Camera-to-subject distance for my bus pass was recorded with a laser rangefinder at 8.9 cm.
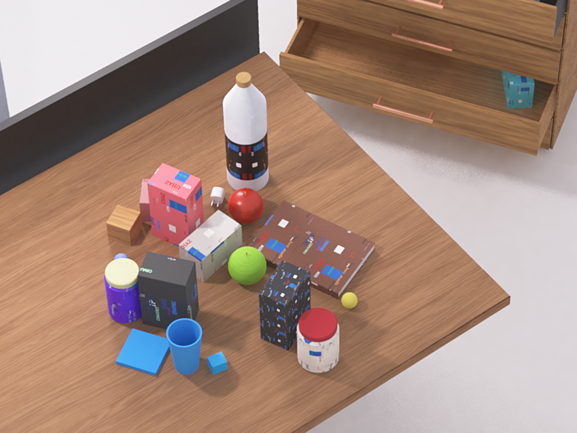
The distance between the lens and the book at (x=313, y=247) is 459 cm.
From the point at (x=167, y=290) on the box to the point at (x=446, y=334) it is 57 cm.
